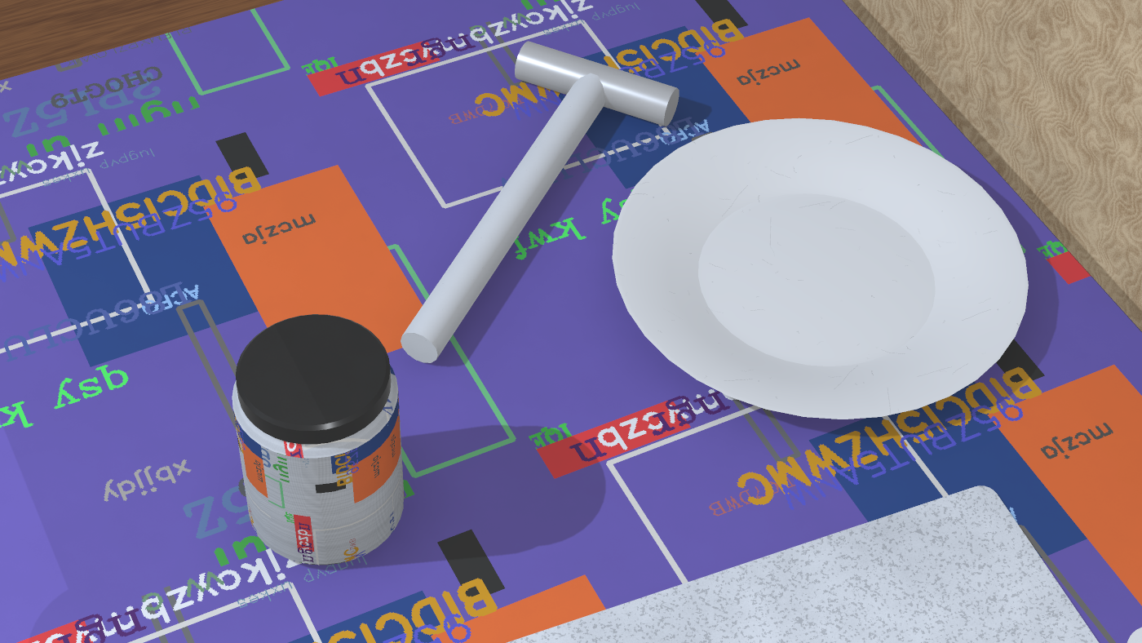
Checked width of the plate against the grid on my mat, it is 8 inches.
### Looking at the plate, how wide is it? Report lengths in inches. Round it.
8

